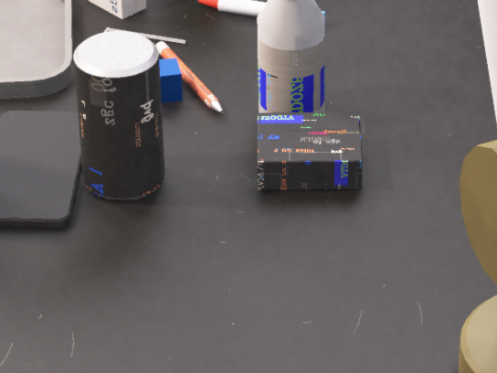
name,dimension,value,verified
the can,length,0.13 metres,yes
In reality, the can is 0.06 metres wide.
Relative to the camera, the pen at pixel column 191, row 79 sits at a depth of 1.77 metres.
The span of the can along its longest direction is 0.13 metres.
